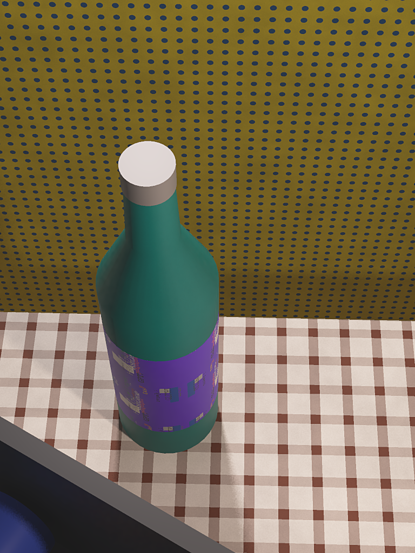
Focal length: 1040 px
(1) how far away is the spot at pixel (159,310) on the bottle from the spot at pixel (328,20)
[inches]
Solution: 17.6
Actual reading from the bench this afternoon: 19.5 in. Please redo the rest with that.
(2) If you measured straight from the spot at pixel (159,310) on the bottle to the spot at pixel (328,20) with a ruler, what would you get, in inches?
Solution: 19.5
